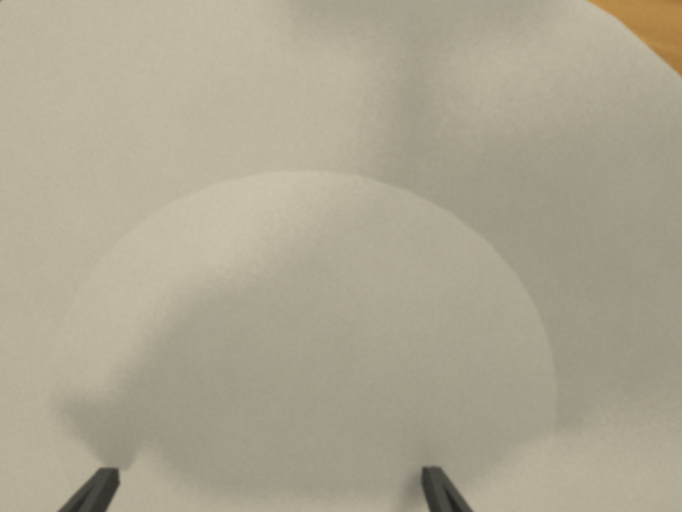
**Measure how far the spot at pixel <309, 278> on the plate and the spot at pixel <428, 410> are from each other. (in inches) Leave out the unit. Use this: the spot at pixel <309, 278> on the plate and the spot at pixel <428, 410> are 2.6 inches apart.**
2.6

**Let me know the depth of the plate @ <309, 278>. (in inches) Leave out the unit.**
7

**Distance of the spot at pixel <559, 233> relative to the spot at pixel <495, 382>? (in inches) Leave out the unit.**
2.3

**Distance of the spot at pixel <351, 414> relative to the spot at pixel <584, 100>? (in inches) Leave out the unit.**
5.1

